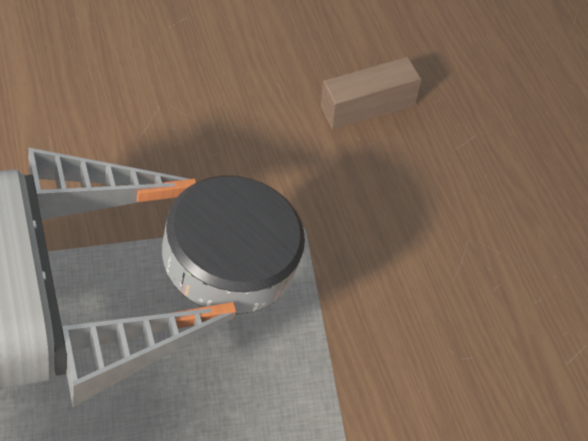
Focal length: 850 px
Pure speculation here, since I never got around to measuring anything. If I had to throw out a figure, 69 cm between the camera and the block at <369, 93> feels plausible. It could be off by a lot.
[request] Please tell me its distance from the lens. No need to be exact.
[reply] 68 cm.
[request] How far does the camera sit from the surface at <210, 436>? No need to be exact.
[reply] 57 cm.
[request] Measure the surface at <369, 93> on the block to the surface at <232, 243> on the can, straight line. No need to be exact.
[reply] 23 cm.
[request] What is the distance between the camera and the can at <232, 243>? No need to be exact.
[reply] 51 cm.
